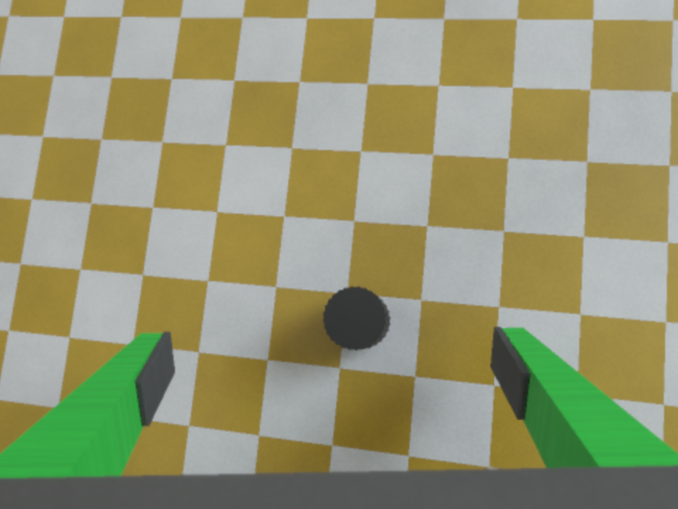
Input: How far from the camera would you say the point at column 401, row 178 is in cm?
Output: 17.2
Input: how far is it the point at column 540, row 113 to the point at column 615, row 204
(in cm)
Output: 3.4
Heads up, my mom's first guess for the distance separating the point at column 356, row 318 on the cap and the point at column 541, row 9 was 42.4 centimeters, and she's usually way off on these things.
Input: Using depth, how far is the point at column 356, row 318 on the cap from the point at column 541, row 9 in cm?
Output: 11.1
